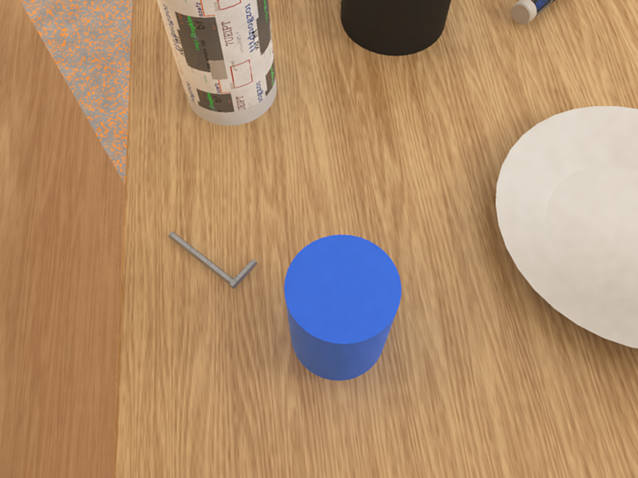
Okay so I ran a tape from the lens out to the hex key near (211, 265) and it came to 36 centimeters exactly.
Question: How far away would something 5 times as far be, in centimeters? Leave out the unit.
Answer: 180

